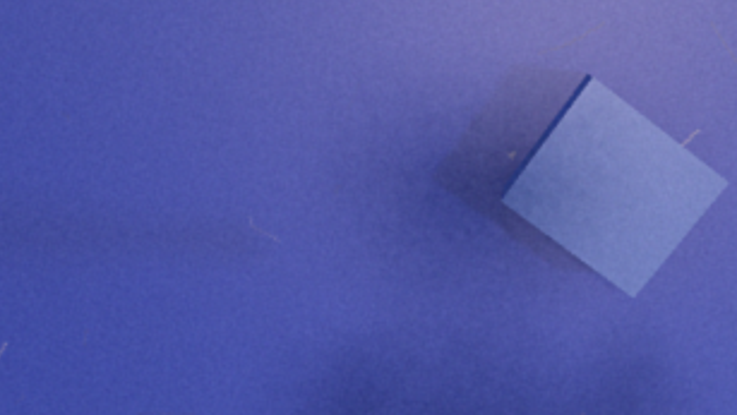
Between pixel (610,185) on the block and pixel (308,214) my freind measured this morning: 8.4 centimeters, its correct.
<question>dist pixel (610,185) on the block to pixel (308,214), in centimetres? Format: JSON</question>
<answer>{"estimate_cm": 8.4}</answer>
